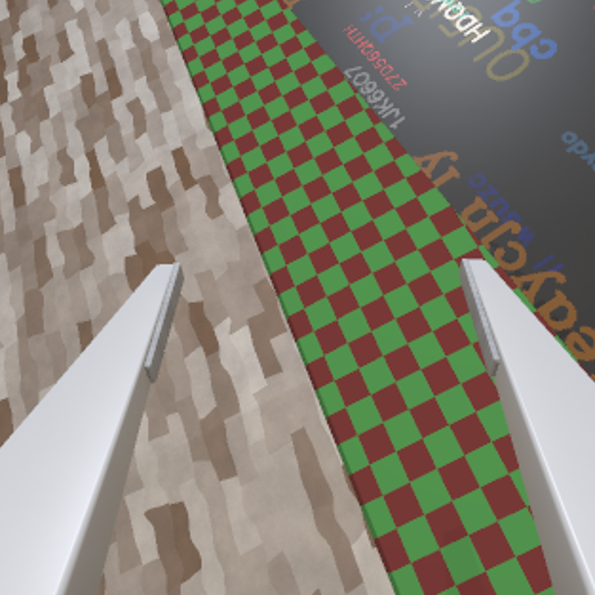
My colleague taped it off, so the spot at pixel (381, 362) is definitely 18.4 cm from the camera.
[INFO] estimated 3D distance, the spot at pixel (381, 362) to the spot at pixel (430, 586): 6.4 cm
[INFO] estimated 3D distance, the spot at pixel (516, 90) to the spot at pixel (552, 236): 6.3 cm
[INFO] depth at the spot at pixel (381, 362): 18.4 cm
